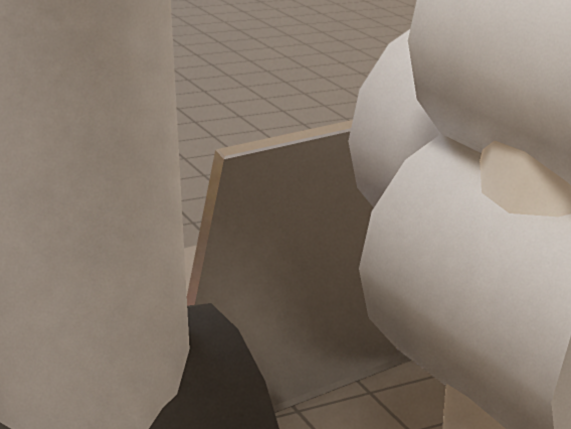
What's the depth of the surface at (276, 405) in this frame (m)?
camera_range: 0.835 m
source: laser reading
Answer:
0.835 m
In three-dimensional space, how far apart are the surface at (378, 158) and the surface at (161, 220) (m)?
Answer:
0.186 m
